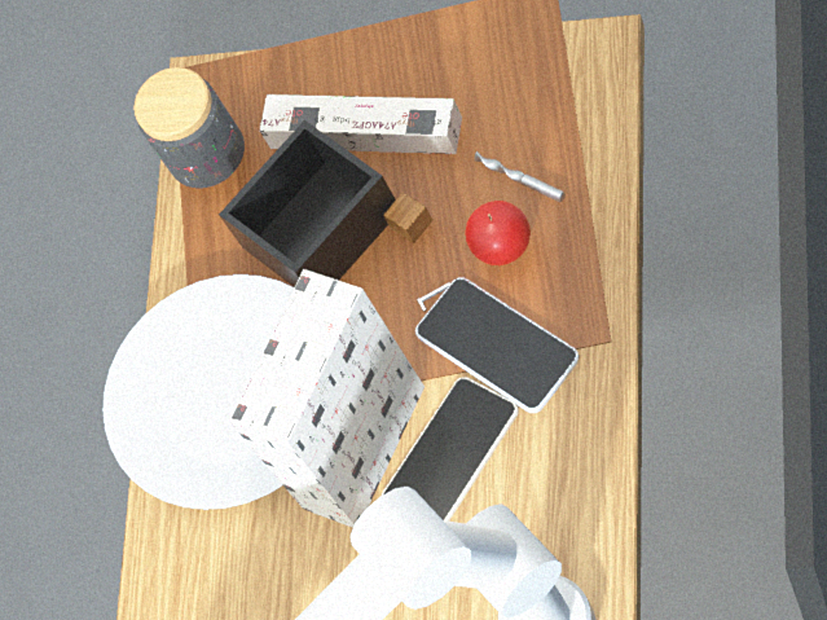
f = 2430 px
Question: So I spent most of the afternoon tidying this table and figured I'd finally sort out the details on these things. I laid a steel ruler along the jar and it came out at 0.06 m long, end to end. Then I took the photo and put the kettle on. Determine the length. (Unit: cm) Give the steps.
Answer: True size ≈ 6.0 cm (given)
No estimate is needed, so the answer is 6.0 cm.
